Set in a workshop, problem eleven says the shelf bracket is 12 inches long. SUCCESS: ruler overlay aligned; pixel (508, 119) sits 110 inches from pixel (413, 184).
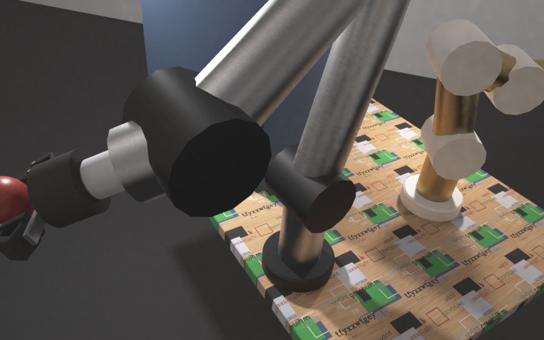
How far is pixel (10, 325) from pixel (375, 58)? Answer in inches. 72.8 inches
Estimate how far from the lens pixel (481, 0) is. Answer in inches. 144.4 inches
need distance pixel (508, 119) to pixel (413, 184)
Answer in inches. 110 inches
